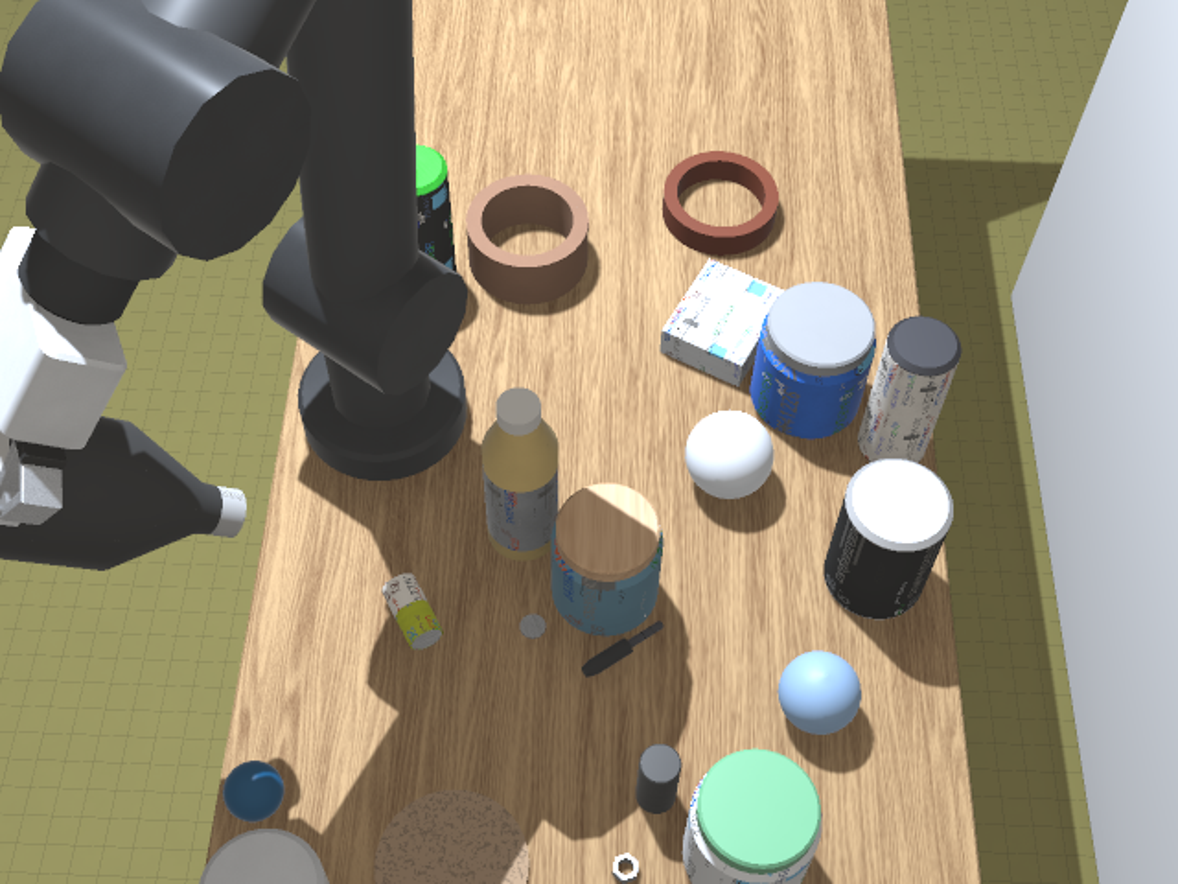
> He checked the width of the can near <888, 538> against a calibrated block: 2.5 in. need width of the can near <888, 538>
2.5 in
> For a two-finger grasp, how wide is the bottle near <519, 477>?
about 1.8 in
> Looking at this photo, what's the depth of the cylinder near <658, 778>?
about 34.1 in
